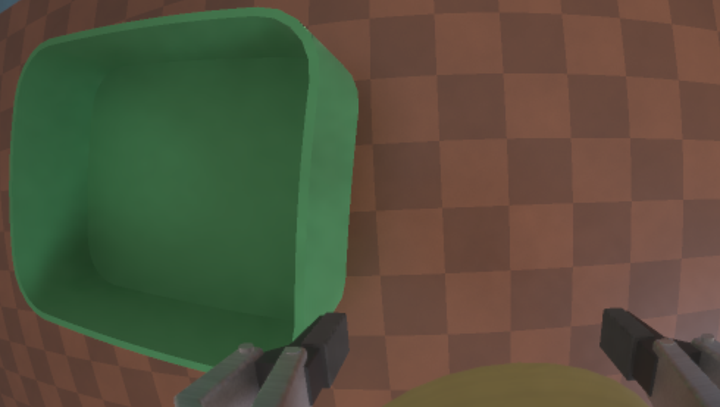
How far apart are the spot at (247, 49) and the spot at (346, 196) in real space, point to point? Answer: roughly 0.104 m
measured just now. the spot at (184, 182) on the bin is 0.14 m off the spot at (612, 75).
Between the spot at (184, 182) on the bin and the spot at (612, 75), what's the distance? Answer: 0.14 m
